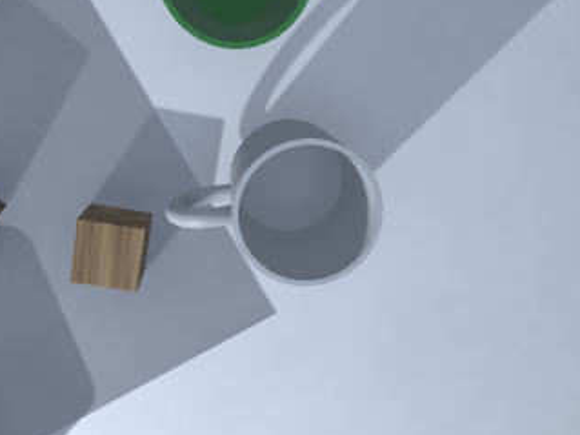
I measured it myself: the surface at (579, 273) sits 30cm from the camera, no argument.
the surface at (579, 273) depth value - 30cm
